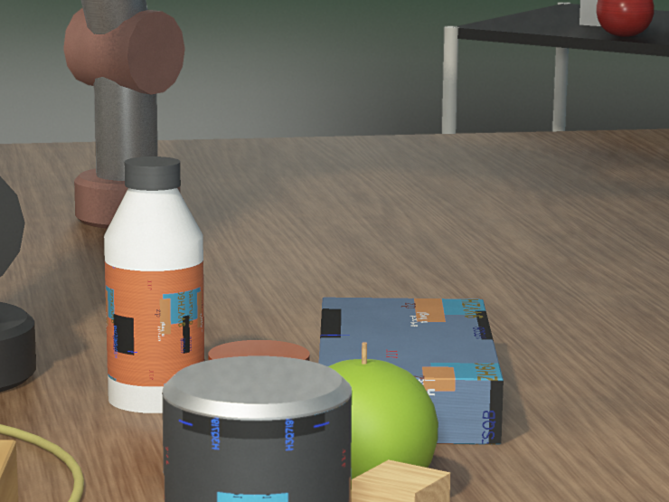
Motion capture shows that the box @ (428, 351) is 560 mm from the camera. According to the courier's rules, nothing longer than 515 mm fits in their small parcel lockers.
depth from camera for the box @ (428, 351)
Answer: 560 mm
